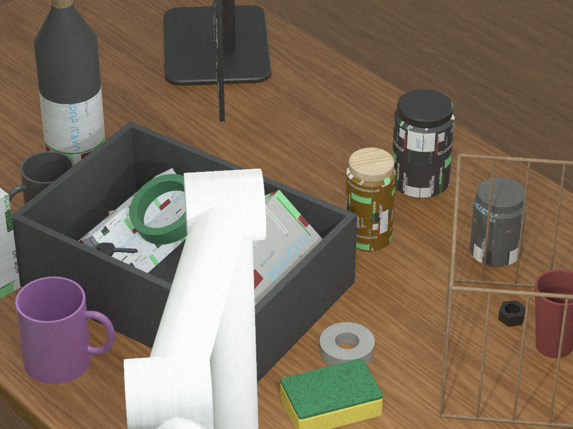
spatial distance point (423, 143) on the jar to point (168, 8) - 0.66 m
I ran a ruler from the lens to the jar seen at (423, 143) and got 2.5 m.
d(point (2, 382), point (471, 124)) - 1.93 m
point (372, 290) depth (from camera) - 2.41 m
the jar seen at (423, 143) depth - 2.5 m
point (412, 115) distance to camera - 2.49 m
